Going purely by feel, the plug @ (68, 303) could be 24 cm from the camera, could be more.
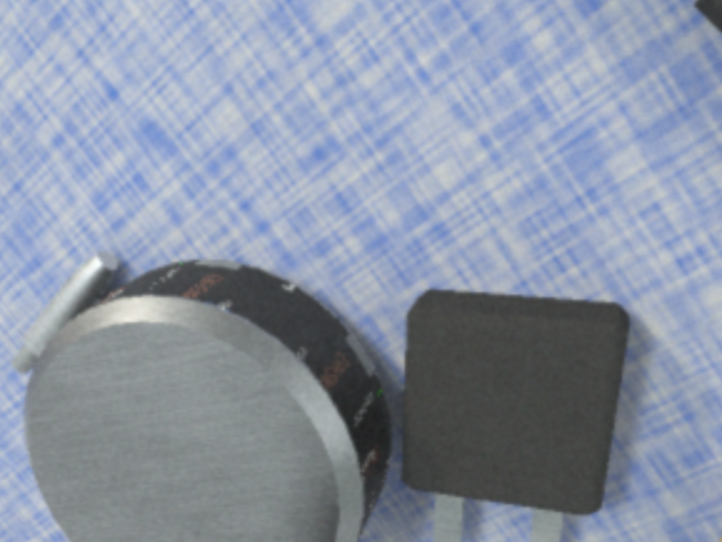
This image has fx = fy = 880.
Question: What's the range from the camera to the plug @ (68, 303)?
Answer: about 21.3 cm

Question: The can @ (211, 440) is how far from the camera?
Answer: about 18.2 cm

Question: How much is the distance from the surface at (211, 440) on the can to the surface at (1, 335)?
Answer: about 8.6 cm

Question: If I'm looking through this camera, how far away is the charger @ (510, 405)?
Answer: about 18.3 cm

